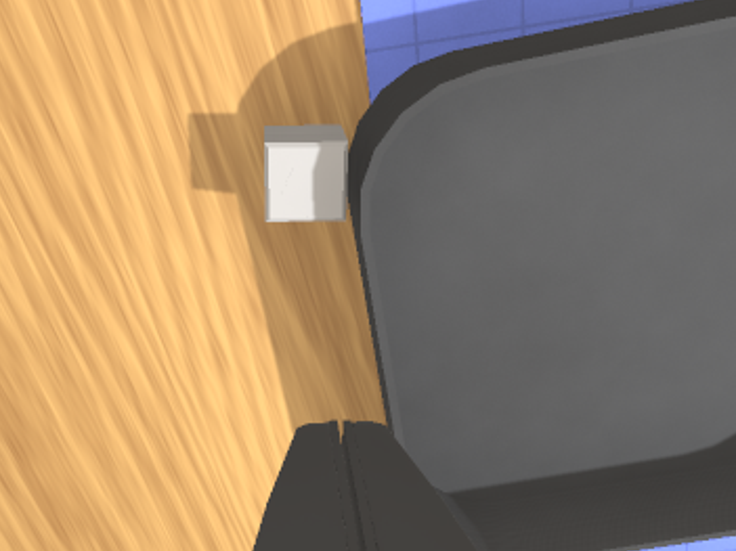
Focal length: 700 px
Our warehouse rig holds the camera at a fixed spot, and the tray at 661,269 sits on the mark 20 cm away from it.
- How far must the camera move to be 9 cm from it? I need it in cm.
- 11 cm
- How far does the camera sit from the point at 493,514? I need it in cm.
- 22.1 cm
